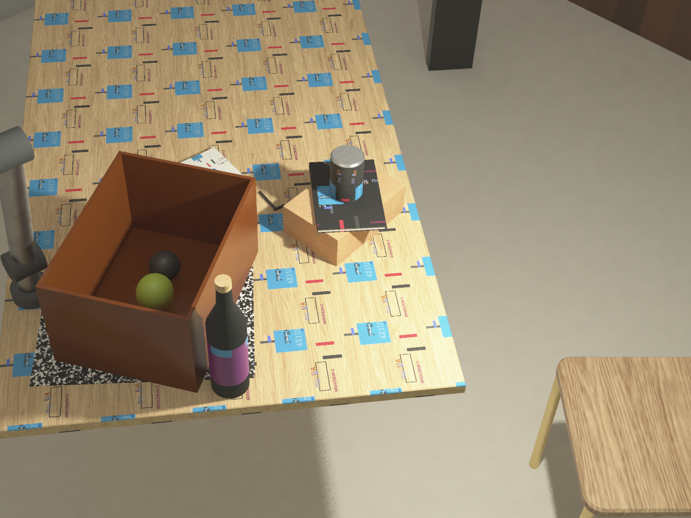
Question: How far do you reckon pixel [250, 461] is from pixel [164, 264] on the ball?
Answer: 0.92 m.

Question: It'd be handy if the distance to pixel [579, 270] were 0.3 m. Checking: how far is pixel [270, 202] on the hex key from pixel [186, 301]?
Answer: 0.35 m.

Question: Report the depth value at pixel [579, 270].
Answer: 3.45 m.

